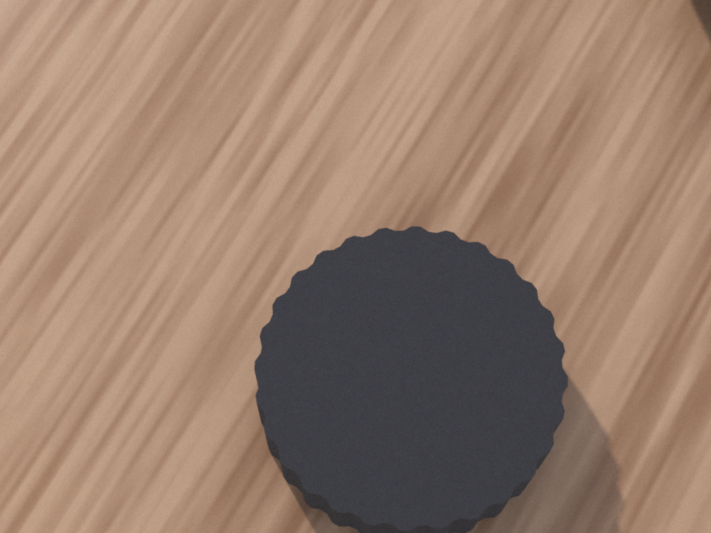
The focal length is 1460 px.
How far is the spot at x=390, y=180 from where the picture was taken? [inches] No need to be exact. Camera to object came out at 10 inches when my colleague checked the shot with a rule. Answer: 10
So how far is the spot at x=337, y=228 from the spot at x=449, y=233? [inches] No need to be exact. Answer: 1
